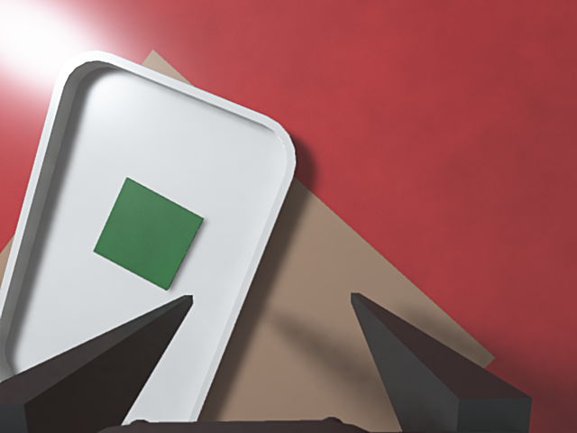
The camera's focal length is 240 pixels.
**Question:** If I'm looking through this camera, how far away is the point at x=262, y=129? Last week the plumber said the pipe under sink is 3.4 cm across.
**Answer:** The camera is 15.3 cm from the point at x=262, y=129.

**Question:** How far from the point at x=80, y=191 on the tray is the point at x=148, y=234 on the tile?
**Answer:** Around 5.3 cm.

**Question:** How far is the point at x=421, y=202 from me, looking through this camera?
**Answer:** The point at x=421, y=202 sits about 15.7 cm away.

